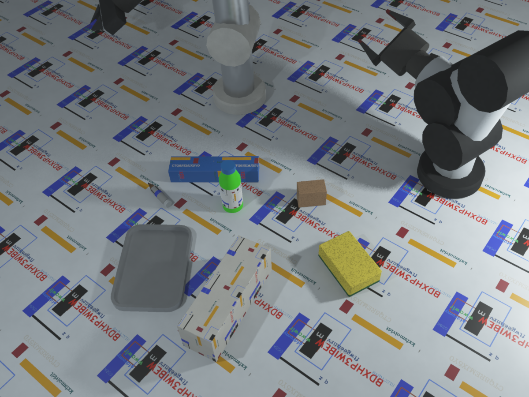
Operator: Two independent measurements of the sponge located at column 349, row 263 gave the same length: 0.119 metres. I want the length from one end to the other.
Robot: 0.119 metres
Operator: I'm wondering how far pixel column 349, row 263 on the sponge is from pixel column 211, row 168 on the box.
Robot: approx. 0.387 metres
